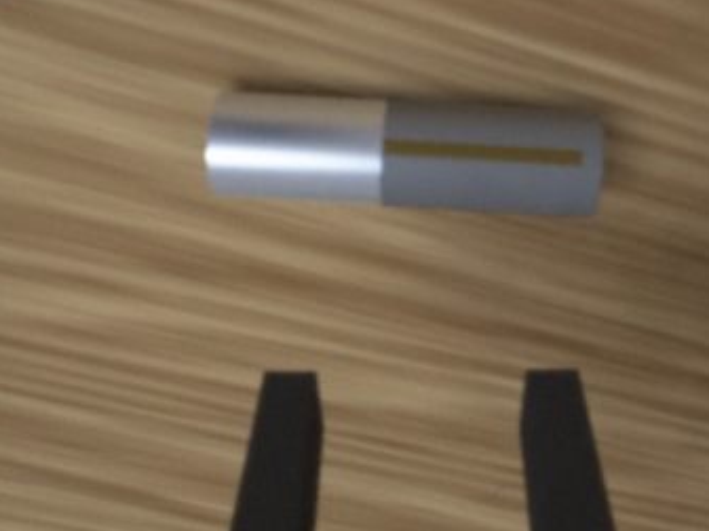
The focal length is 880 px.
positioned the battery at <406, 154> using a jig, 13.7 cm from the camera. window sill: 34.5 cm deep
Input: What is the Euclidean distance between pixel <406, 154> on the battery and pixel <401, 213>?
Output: 3.3 cm
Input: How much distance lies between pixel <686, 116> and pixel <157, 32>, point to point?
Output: 8.9 cm
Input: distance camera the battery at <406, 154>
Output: 13.7 cm
